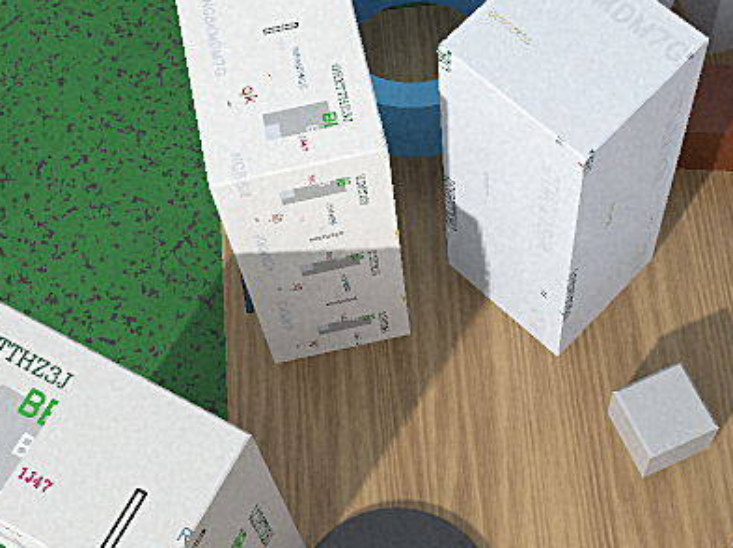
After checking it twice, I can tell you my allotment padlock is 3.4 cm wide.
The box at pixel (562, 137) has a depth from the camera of 48.1 cm.
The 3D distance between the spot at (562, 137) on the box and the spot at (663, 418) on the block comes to 17.1 cm.
